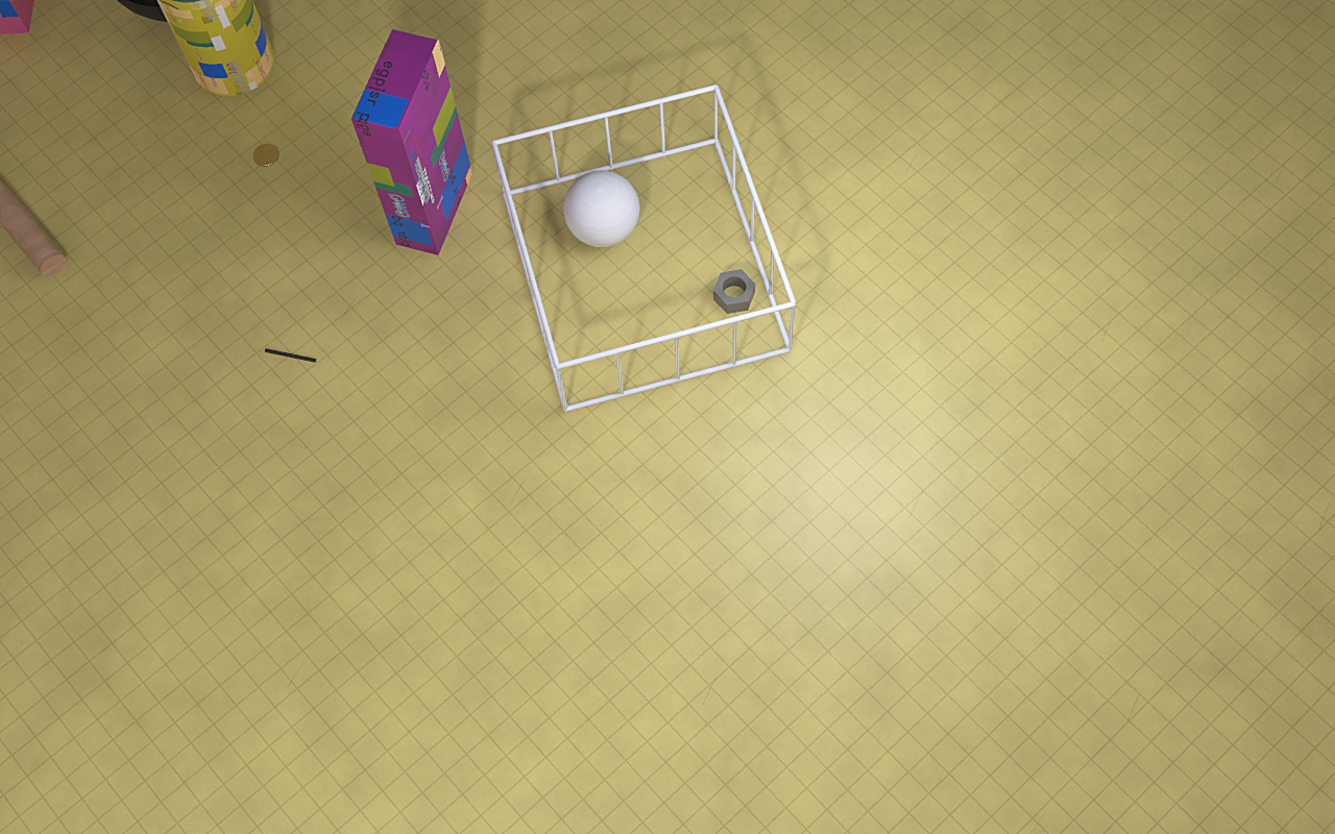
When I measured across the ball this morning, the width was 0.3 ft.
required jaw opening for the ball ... 0.3 ft
